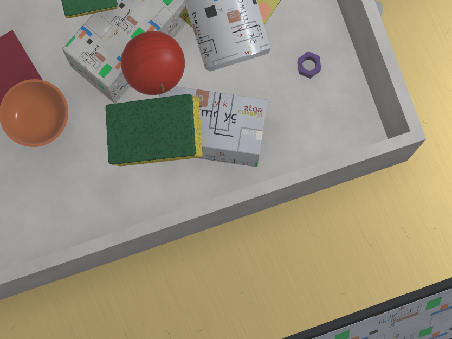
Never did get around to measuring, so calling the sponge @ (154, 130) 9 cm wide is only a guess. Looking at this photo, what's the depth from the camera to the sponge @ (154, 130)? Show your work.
Real span ≈ 6.9 cm
Edge pixels: (150, 99), (157, 161)
Apparent span = sqrt((157 - 150)^2 + (161 - 99)^2) = 62 px
Focal length ≈ 1070 px
Distance = focal length * real span / apparent span = 1070 * 6.9 / 62 = 119.1 cm
